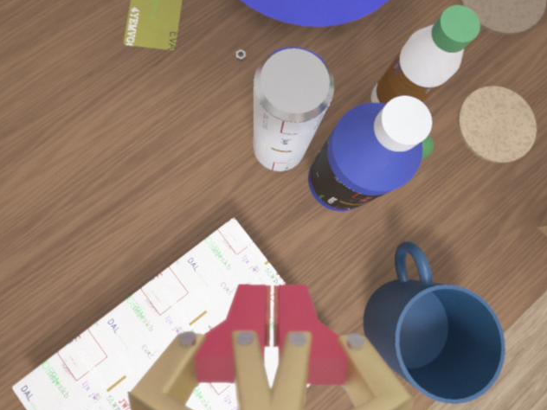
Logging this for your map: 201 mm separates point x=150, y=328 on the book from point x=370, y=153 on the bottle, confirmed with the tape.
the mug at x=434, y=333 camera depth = 292 mm.
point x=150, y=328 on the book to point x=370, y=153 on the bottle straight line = 201 mm.
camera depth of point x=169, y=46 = 321 mm.
